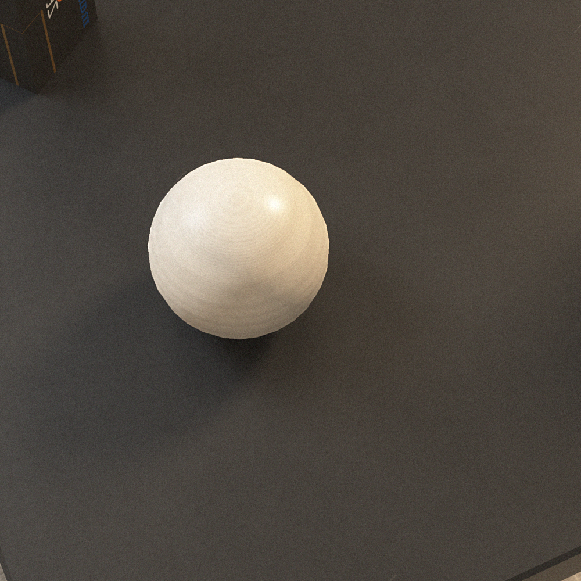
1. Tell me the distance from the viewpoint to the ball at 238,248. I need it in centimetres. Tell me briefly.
It's about 50 centimetres away.
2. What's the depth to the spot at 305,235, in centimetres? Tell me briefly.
About 51.2 centimetres.
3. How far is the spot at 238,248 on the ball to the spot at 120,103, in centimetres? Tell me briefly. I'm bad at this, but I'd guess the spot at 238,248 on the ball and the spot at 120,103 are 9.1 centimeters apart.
Around 13.8 centimetres, point to point.
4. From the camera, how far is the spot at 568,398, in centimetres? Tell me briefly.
54 centimetres.
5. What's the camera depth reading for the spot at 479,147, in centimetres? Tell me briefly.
The depth is 59.8 centimetres.
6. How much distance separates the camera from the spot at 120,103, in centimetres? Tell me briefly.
It's roughly 60.9 centimetres from the lens.
